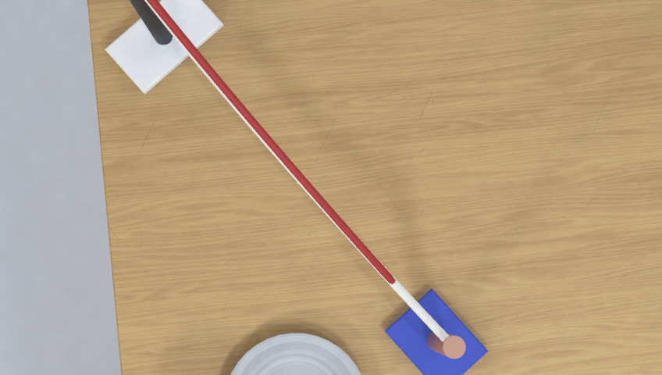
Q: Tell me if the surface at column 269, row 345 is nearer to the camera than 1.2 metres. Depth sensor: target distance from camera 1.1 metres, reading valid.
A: Yes.
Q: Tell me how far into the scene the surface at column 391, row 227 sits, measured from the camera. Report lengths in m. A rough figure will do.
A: 1.1 metres.
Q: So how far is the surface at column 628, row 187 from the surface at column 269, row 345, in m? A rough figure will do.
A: 0.4 metres.
